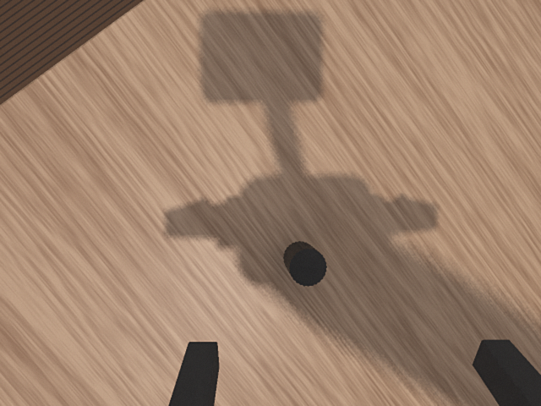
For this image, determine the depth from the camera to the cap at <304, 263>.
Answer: 170 millimeters
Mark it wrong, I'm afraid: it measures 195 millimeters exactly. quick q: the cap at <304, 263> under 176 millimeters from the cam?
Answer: no
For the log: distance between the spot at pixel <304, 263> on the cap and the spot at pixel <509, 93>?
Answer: 188 millimeters
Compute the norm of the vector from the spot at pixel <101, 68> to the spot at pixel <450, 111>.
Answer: 233 millimeters
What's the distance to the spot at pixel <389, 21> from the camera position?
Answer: 223 millimeters
